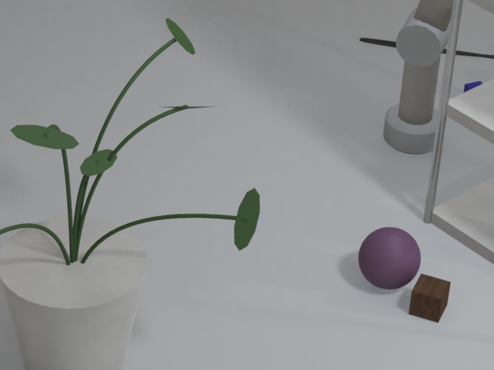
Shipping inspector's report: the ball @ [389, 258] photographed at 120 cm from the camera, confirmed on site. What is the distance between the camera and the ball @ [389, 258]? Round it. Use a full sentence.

In camera coordinates, the ball @ [389, 258] has a depth of 120 cm.

